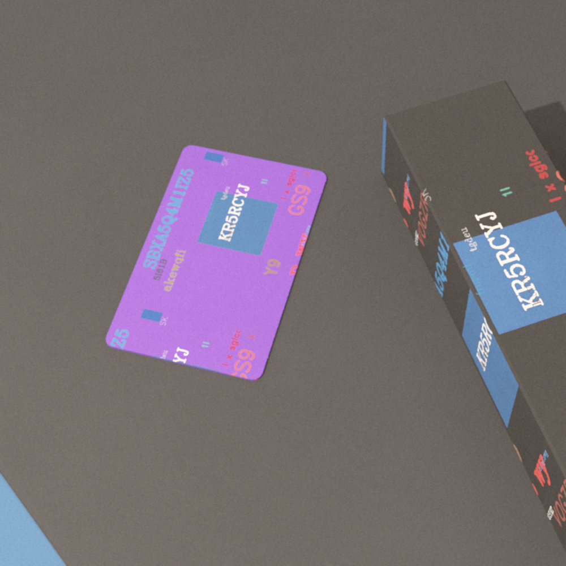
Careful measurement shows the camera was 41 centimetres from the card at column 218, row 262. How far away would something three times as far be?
123 centimetres

